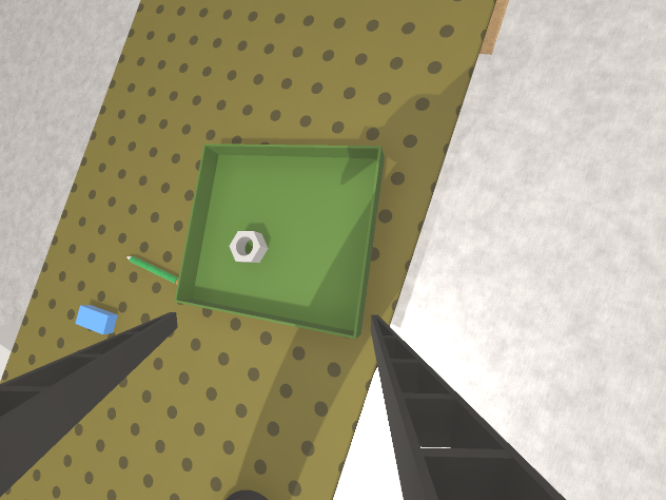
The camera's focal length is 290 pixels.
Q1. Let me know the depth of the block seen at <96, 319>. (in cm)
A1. 43 cm

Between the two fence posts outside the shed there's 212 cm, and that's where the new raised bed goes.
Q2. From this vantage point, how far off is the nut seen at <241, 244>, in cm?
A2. 38 cm

